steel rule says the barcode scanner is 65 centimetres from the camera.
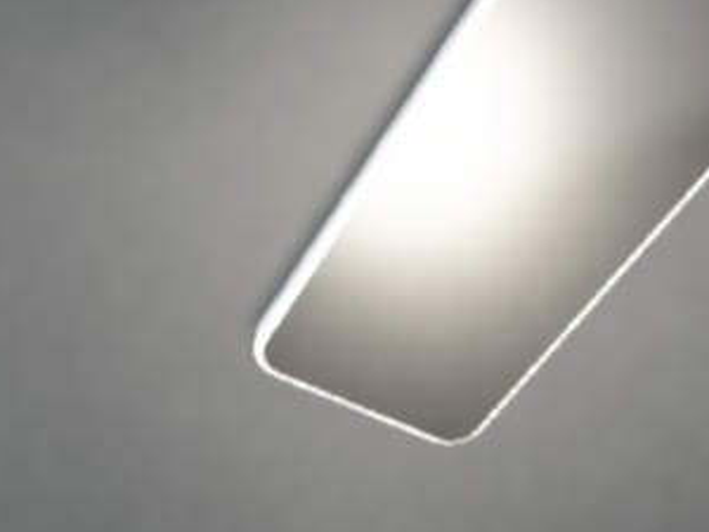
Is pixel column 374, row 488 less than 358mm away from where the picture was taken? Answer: yes
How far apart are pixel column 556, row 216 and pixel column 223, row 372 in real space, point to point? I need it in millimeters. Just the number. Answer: 106
